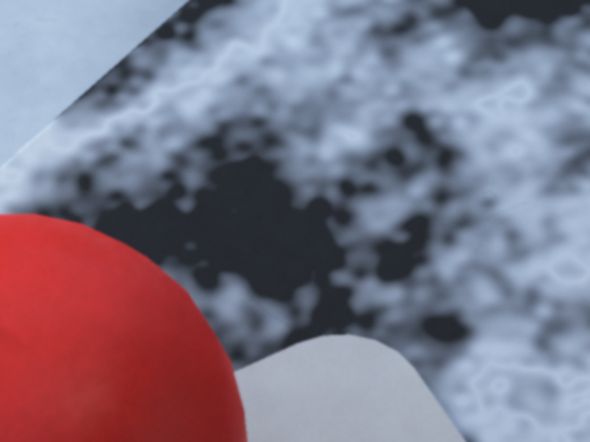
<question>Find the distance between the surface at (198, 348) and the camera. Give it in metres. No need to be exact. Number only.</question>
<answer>0.46</answer>
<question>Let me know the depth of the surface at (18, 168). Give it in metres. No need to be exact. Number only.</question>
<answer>0.56</answer>
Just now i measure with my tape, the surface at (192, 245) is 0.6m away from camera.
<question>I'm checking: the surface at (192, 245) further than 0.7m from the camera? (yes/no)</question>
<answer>No</answer>
